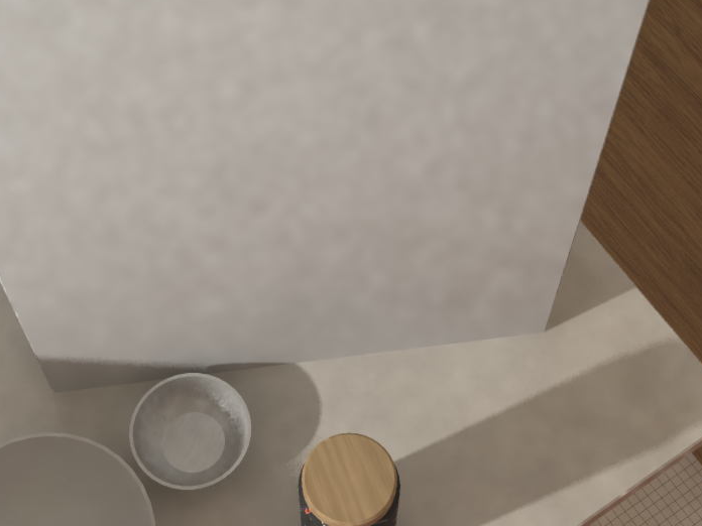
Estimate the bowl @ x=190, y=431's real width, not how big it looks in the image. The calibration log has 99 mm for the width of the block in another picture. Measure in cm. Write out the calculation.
Depth ≈ 122.0 cm
Edge pixels: (129, 431), (250, 431)
Span in pixels = 250 - 129 = 121 px
Focal length ≈ 1440 px
Actual span = depth * span in pixels / focal length = 122.0 * 121 / 1440 = 10.3 cm
